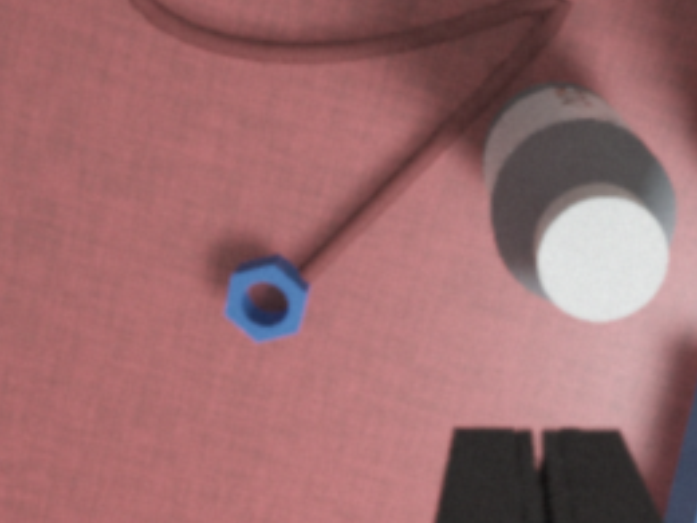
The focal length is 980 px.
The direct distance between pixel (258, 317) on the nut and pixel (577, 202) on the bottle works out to 16 cm.
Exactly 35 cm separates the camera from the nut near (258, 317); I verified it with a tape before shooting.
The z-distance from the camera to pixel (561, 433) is 13 cm.
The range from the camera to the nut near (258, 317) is 35 cm.
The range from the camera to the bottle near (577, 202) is 22 cm.
